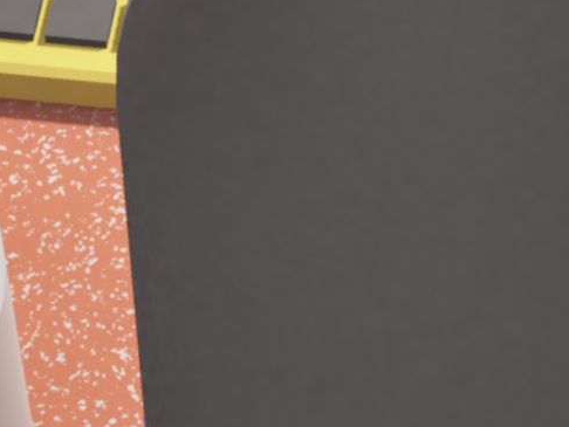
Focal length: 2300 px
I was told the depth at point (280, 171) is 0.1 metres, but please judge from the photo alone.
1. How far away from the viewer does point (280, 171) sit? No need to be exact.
0.27 metres
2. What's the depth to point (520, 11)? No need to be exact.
0.26 metres
